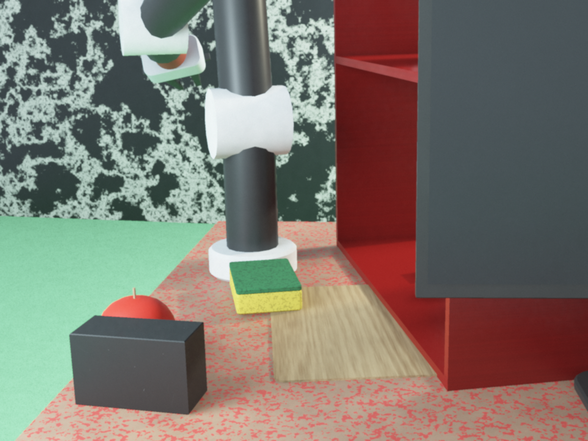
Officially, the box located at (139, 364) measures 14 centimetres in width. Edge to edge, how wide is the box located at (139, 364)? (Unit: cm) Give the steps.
Actual span = 14.0 cm (from the question)
No estimate is needed, so the answer is 14.0 cm.
